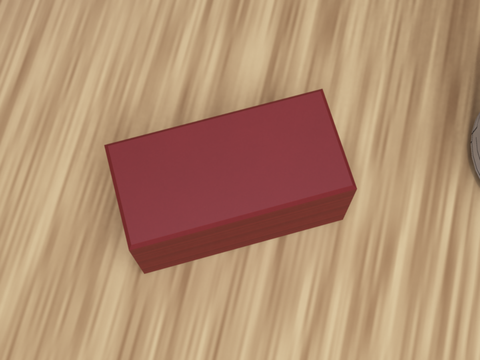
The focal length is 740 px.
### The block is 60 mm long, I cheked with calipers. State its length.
60 mm

